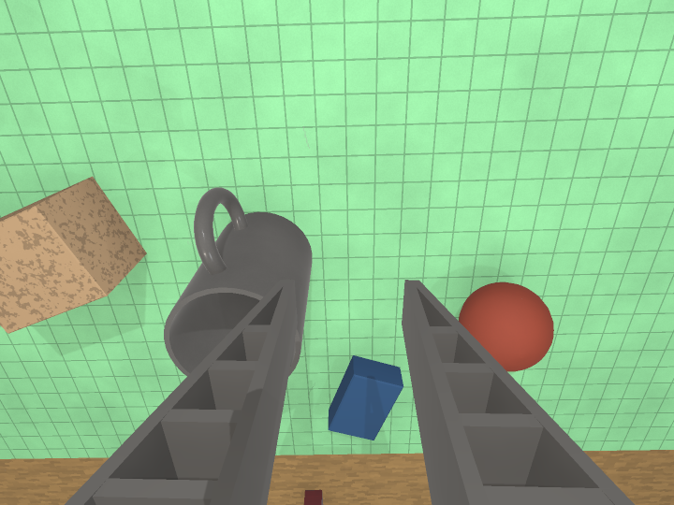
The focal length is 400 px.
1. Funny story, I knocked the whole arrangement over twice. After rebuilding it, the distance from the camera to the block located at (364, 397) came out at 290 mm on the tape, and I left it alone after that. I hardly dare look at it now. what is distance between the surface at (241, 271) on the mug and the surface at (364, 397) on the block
159 mm
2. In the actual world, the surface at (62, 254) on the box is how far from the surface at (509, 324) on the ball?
243 mm
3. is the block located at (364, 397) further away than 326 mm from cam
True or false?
false
